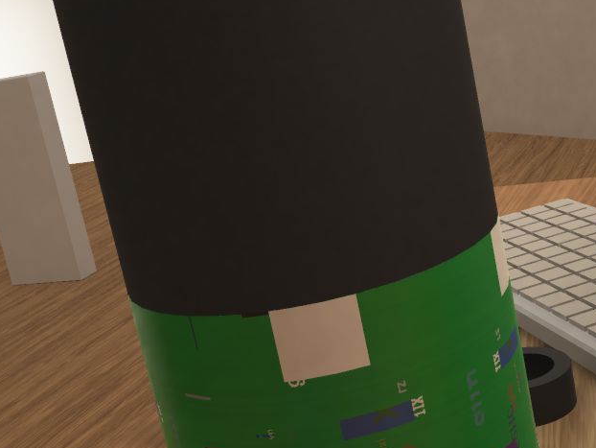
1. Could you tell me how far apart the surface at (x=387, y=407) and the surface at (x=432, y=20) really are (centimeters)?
7.8 cm
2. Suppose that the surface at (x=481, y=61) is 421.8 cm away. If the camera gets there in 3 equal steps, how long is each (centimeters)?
140.6 cm
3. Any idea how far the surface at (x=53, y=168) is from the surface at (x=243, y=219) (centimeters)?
317.1 cm
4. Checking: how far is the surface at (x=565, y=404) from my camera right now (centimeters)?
44.8 cm
